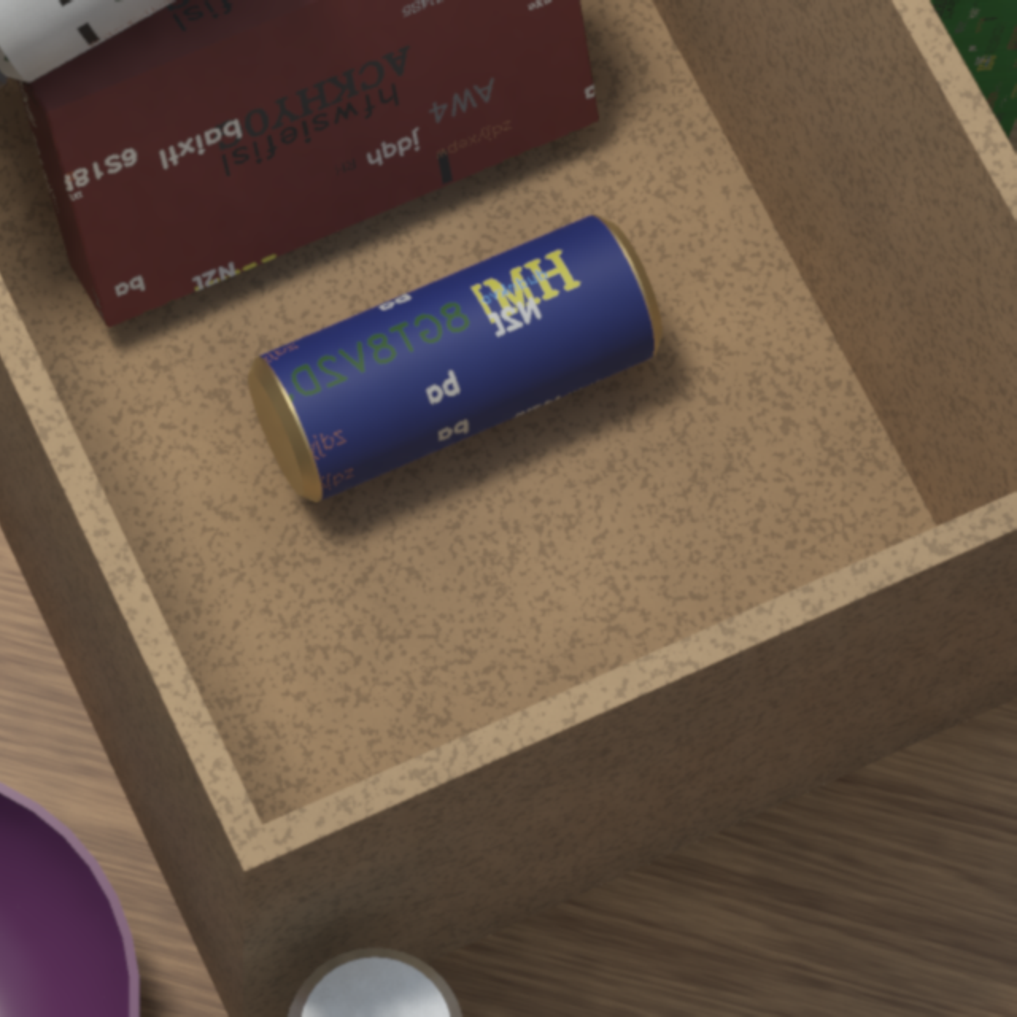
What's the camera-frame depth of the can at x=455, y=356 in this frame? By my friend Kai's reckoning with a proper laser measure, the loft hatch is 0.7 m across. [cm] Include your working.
True size ≈ 5.2 cm
Opposite edges: (426, 285), (487, 428)
Size in pixels = √((487 - 426)² + (428 - 285)²) = 155 px
Focal length ≈ 4380 px
Depth = focal length · true size / size in pixels = 4380 · 5.2 / 155 = 146.9 cm
